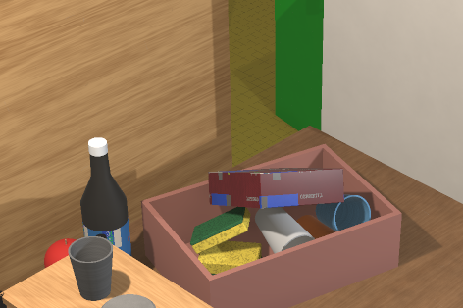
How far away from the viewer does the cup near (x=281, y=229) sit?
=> 2.24 meters
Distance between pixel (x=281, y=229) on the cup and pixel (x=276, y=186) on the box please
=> 0.12 meters
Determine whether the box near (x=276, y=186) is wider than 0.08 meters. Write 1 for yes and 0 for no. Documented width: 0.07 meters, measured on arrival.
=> 0
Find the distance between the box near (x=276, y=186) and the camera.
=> 2.35 meters
